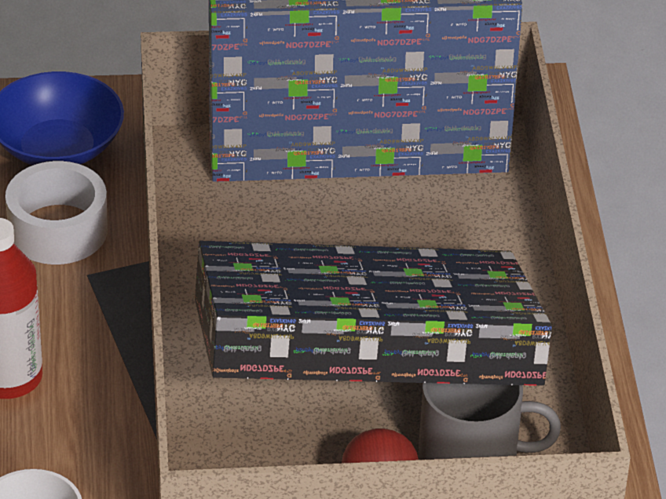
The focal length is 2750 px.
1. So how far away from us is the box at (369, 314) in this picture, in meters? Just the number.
2.38
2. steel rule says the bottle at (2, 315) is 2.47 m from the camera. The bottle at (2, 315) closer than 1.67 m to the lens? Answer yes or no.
no
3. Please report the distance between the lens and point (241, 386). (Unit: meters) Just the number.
2.56
